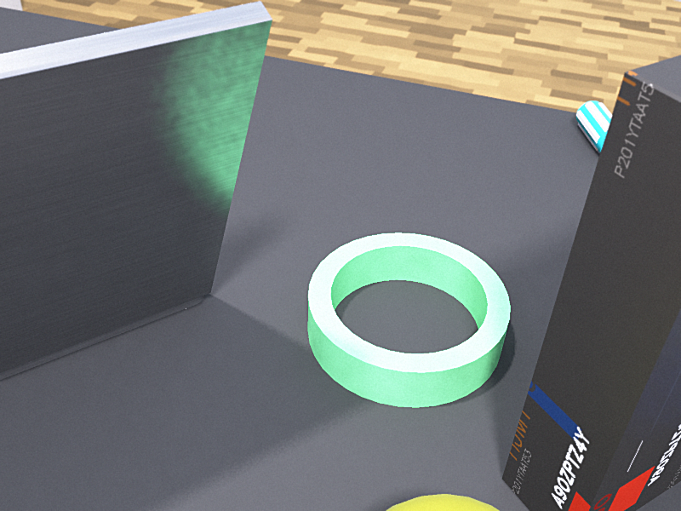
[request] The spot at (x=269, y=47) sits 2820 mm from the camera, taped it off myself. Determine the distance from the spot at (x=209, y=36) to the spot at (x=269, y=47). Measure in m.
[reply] Approximately 2.669 m.
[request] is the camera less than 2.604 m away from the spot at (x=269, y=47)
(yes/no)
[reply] No.
